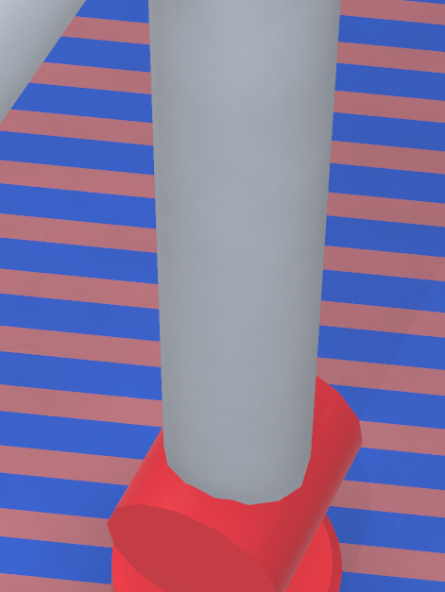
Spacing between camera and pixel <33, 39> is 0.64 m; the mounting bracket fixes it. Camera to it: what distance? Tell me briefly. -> Measured from the camera, pixel <33, 39> is 0.64 m away.
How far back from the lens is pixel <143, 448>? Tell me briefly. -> Along the camera's viewing axis, pixel <143, 448> is 1.102 m out.
